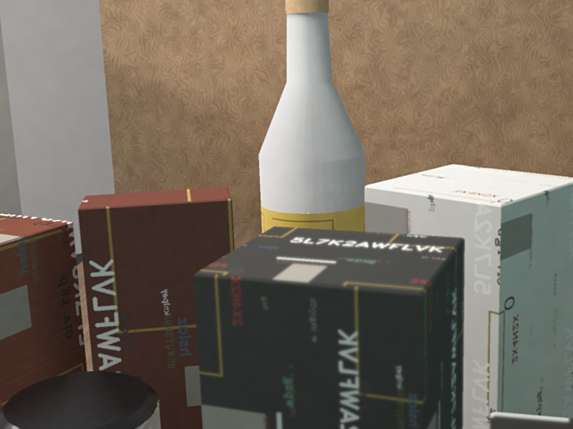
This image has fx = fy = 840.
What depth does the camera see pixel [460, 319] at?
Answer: 11.8 inches
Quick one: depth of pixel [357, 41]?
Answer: 44.6 inches
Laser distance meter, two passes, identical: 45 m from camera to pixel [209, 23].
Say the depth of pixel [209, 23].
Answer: That 45 m doesn't fit this picture. I'd estimate 45.2 inches.
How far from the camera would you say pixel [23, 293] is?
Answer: 18.8 inches
